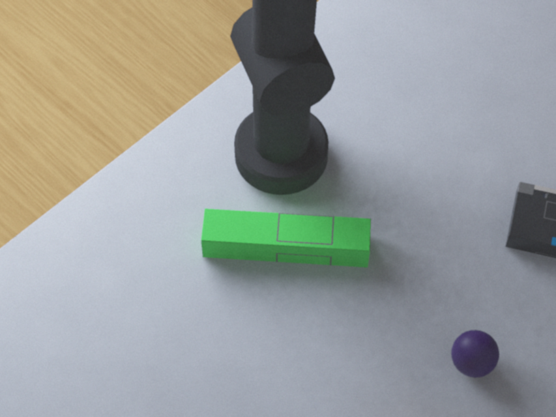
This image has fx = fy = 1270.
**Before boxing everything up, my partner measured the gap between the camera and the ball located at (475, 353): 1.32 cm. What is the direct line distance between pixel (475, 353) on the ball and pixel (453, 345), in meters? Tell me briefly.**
About 0.03 m.

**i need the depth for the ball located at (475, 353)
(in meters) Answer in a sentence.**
It looks closer to 1.32 m, so I'd double-check that 1.32 cm.

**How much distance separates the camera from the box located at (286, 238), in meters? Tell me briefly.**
Depth: 1.4 m.

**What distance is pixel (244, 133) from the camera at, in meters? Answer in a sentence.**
I'd estimate 1.47 m.

